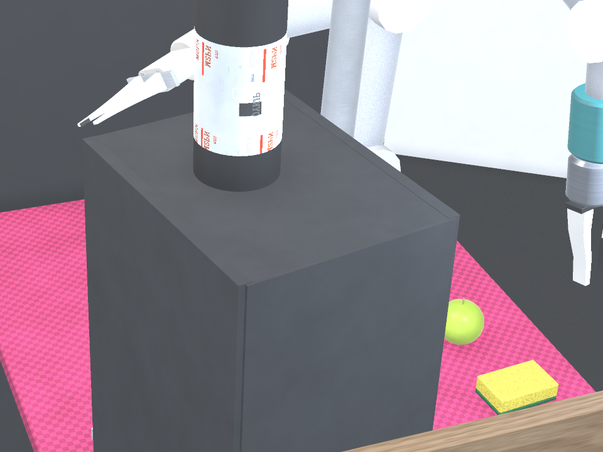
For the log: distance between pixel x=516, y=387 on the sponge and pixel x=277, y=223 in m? ~0.68 m
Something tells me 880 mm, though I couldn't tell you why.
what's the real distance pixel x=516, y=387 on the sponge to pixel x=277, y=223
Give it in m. ~0.68 m
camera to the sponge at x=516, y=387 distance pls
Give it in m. ~1.89 m
